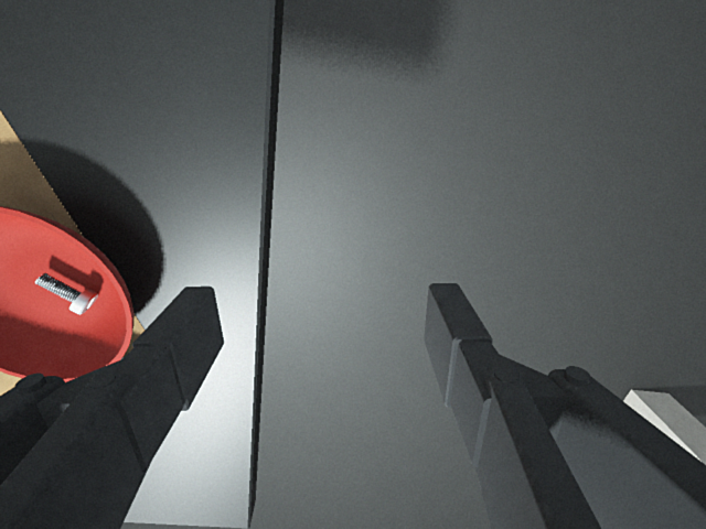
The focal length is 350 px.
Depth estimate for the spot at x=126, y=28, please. approx. 161 mm
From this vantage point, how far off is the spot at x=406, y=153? approx. 909 mm
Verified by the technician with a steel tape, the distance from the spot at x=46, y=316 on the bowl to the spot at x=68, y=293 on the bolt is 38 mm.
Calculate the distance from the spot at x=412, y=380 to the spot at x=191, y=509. approx. 1014 mm
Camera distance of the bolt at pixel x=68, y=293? approx. 204 mm
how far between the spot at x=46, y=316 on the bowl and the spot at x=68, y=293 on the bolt 38 mm
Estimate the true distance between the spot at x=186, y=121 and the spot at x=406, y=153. approx. 787 mm
